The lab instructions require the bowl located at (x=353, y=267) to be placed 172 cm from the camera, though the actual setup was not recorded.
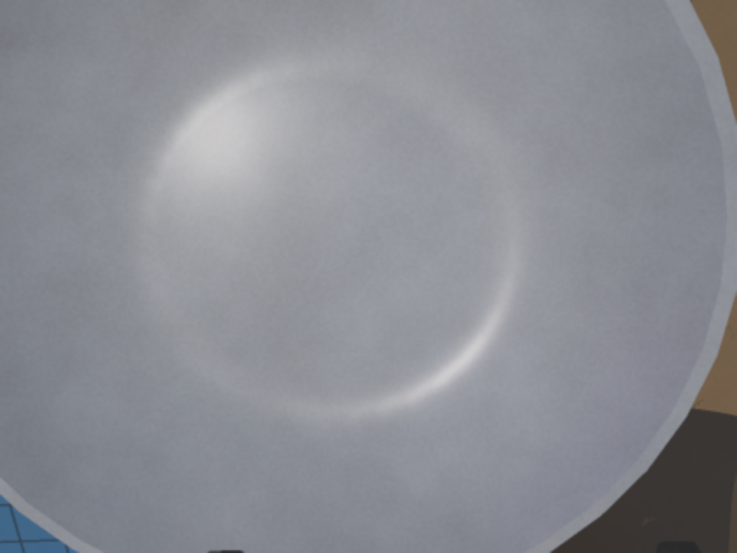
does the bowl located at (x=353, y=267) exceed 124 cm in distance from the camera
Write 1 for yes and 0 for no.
0
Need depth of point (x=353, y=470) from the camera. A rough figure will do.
16 cm
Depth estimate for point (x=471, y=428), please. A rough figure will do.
15 cm
